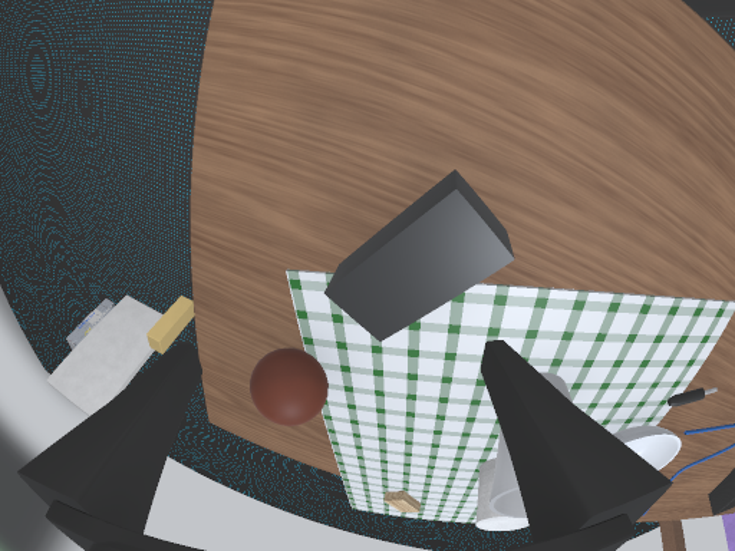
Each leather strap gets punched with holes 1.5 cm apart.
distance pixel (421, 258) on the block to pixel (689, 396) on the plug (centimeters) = 27.2
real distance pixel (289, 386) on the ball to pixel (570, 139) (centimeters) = 21.1
